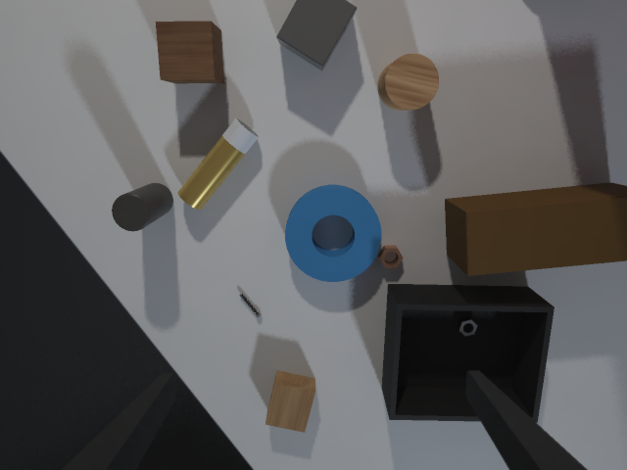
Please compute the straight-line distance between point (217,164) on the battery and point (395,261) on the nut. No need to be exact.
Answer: Roughly 0.15 meters
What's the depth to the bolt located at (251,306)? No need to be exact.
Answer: Roughly 0.39 meters
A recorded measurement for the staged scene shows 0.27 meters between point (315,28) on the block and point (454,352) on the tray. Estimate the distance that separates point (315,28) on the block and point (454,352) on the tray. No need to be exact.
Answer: 0.27 meters
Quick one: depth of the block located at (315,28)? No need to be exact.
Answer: Roughly 0.31 meters
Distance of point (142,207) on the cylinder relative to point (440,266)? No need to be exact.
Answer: Roughly 0.23 meters
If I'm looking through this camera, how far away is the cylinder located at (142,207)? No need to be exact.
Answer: Roughly 0.32 meters
